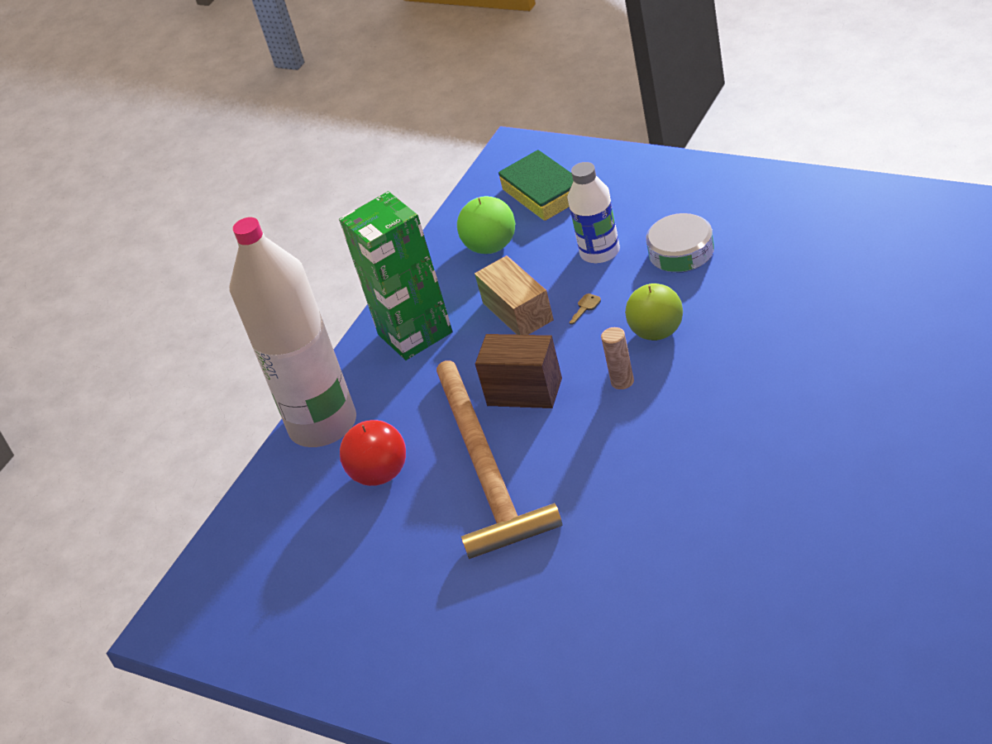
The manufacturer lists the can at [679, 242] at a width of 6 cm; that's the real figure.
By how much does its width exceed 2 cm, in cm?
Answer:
It works out to 4 cm.
